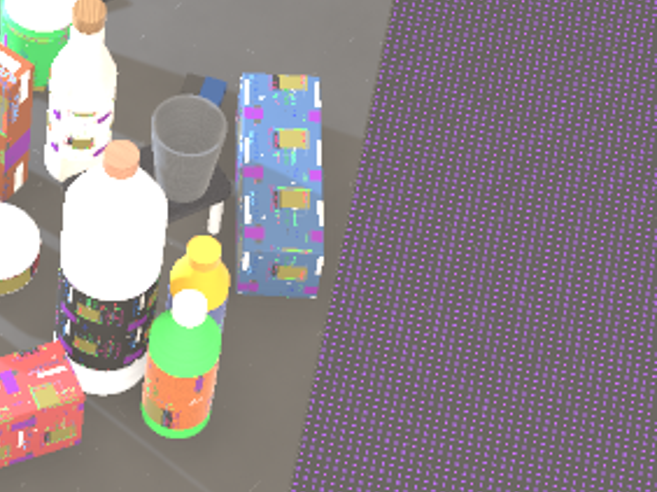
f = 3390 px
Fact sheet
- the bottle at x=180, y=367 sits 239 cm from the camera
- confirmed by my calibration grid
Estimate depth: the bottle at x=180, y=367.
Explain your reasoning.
Depth = 239.0 cm, as given
No estimate is needed, so the answer is 239.0 cm.
